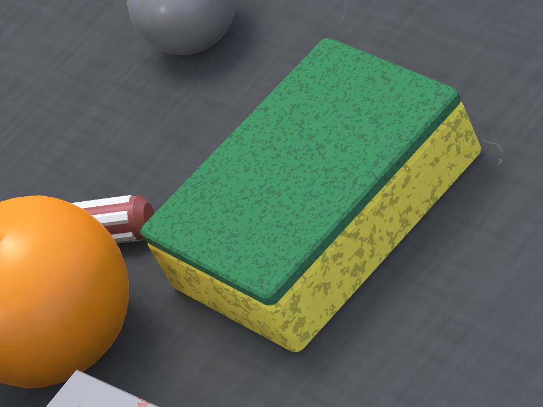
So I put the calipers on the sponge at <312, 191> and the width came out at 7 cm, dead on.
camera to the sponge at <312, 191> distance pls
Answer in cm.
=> 73 cm
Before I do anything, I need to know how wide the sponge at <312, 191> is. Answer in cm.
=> 7 cm
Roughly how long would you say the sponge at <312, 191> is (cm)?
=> 11 cm
